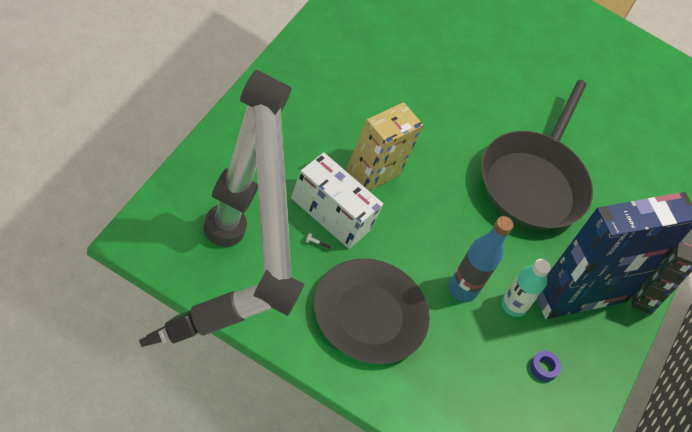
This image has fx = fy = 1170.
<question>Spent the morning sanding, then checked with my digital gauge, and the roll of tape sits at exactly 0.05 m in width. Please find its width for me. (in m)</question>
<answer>0.05</answer>
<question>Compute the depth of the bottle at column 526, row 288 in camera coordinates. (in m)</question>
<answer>2</answer>
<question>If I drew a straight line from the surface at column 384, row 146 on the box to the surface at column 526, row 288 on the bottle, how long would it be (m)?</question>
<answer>0.34</answer>
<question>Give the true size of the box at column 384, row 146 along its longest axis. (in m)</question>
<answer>0.17</answer>
